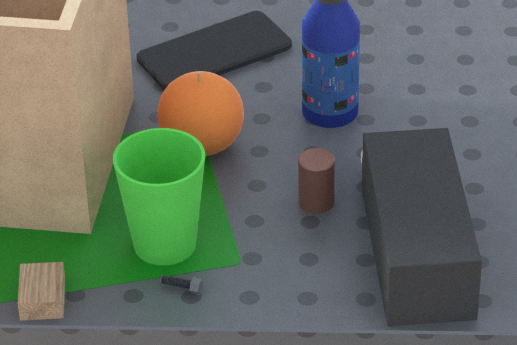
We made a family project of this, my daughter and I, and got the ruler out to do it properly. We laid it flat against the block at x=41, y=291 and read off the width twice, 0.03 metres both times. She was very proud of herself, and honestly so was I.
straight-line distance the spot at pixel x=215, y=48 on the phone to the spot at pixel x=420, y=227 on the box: 0.31 metres
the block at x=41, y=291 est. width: 0.03 metres
